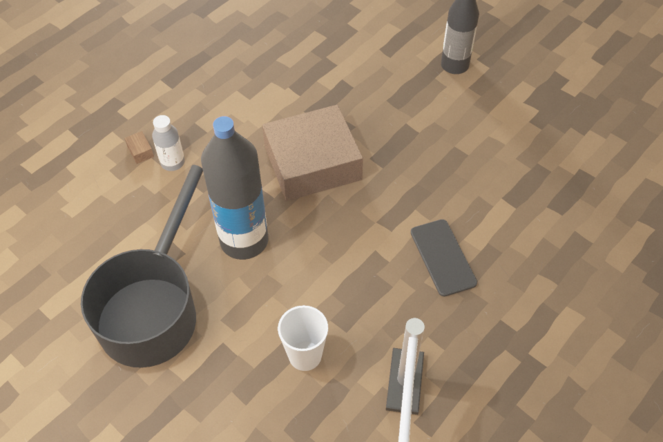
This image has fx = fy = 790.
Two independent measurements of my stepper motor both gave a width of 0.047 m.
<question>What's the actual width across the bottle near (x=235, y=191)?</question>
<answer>The width of the bottle near (x=235, y=191) is 0.08 m.</answer>
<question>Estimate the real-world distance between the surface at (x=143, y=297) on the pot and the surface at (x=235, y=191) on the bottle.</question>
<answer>A straight line from the surface at (x=143, y=297) on the pot to the surface at (x=235, y=191) on the bottle would be 0.27 m long.</answer>
